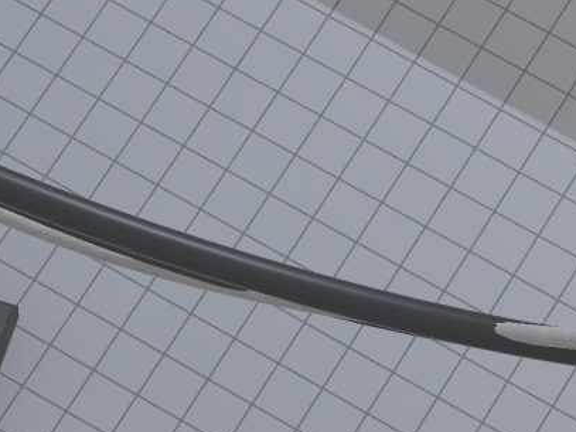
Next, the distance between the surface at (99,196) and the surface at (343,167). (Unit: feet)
0.3 feet.
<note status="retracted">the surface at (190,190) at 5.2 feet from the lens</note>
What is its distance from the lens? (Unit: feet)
4.9 feet.
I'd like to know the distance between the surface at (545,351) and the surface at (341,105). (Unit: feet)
0.9 feet.
